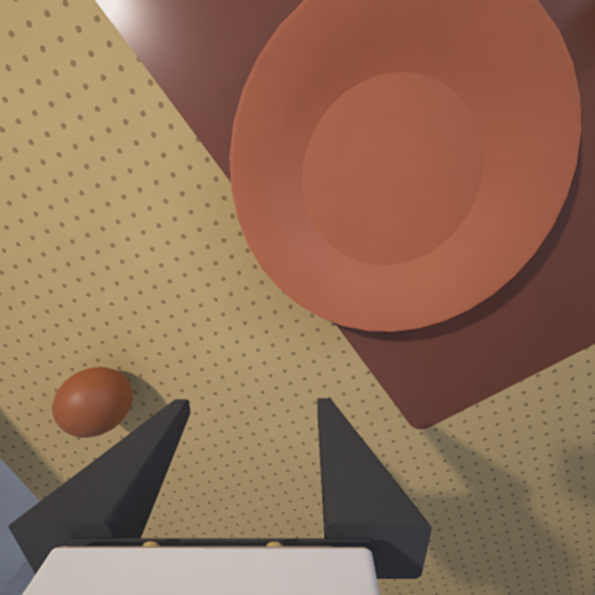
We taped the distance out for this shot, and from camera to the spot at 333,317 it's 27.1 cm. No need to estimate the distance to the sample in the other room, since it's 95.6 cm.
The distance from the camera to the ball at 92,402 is 27.3 cm.
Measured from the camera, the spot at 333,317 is 27.1 cm away.
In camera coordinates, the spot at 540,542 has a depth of 40.4 cm.
